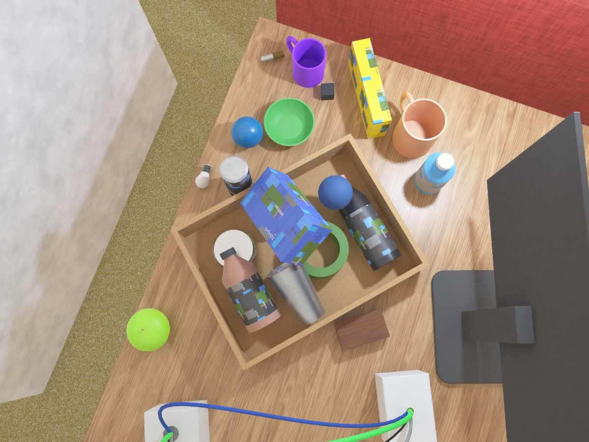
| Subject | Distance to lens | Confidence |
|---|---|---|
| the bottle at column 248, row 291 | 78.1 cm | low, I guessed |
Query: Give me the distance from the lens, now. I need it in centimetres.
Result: About 101.8 cm.
